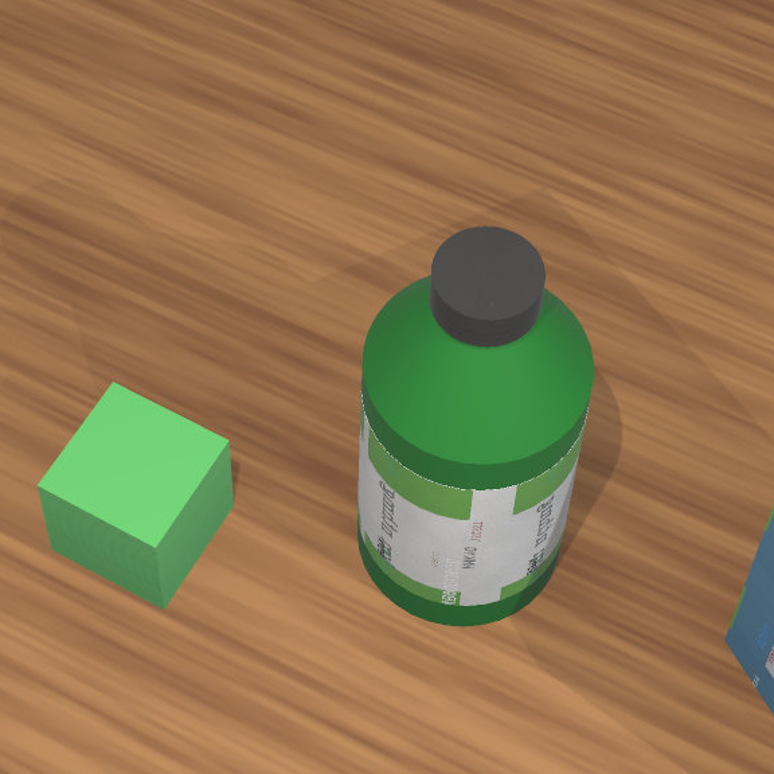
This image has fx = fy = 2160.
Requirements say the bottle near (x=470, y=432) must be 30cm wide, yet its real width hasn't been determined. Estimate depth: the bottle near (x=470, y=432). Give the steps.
Actual size: about 6.3 cm
Opposite edges: (361, 421), (584, 430)
Size in the image = sqrt((584 - 361)^2 + (430 - 421)^2) = 223 px
Depth = focal length * actual size / size in the image = 2160 * 6.3 / 223 = 61.0 cm
